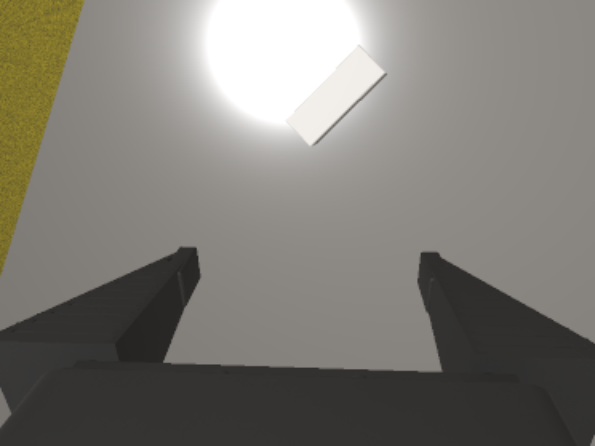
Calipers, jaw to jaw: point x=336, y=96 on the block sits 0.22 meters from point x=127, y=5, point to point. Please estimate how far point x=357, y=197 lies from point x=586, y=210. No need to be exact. approx. 0.18 meters
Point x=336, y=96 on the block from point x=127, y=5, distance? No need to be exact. 0.22 meters
